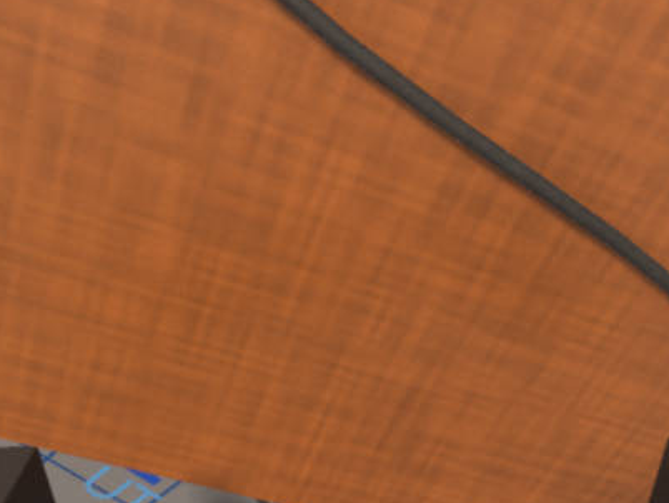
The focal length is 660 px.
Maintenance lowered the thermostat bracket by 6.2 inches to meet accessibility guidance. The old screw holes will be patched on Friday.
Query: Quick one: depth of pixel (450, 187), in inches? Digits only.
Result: 4.7
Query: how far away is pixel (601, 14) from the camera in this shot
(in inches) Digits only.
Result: 4
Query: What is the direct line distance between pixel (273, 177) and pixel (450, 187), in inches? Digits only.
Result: 1.3
